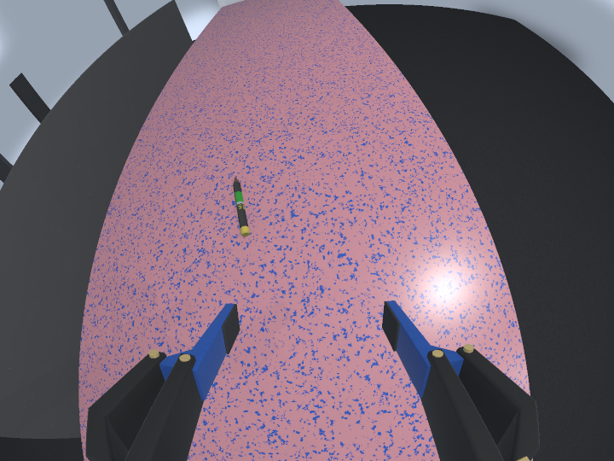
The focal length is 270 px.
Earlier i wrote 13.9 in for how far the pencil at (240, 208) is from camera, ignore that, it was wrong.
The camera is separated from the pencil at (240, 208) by 12.2 in.
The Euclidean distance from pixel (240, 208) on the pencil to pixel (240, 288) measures 3.7 in.
